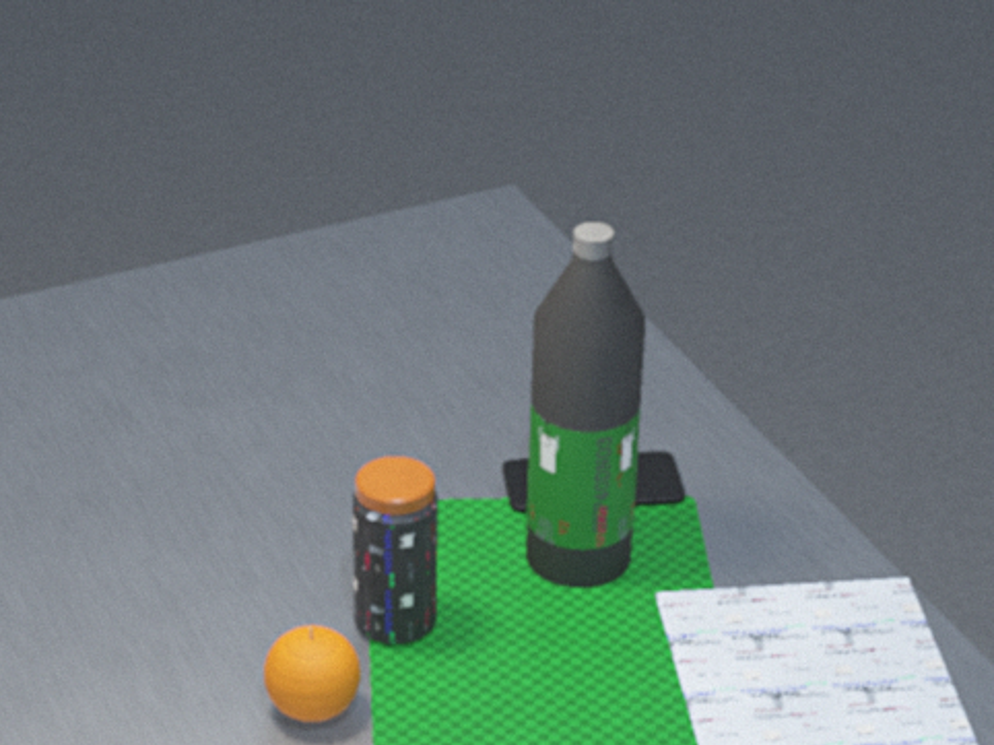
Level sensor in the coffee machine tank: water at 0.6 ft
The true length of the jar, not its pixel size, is 0.5 ft.
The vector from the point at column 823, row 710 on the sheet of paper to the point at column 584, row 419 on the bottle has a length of 1 ft.
